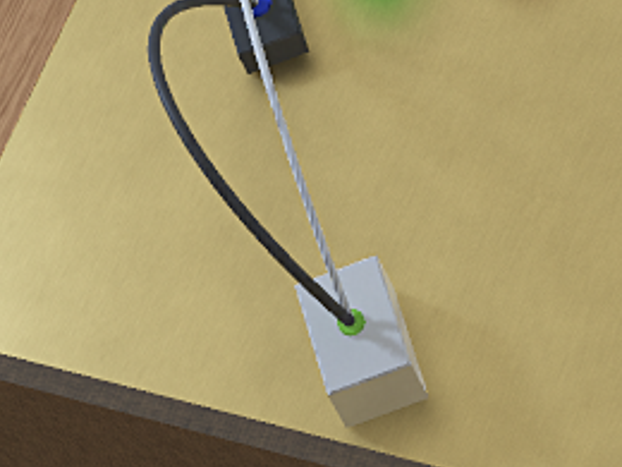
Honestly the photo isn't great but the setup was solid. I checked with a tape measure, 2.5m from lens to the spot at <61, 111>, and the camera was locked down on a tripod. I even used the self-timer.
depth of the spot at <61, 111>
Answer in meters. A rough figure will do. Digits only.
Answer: 2.5
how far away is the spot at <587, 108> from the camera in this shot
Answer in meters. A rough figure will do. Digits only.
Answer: 2.4
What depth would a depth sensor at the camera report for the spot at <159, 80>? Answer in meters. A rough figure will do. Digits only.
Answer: 2.3
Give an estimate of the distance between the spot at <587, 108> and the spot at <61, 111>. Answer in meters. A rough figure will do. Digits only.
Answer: 0.3
